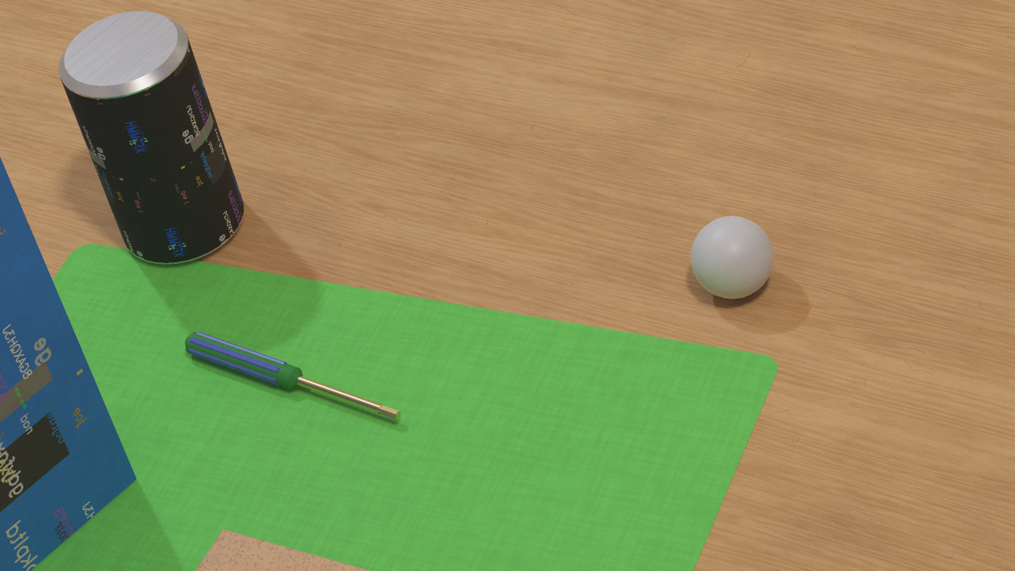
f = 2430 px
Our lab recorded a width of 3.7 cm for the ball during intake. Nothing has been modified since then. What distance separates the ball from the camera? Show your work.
Physical size: about 3.7 cm (given)
Opposite edges: (691, 257), (773, 257)
Apparent size = 773 - 691 = 82 px
Depth = focal length * physical size / apparent size = 2430 * 3.7 / 82 = 109.6 cm
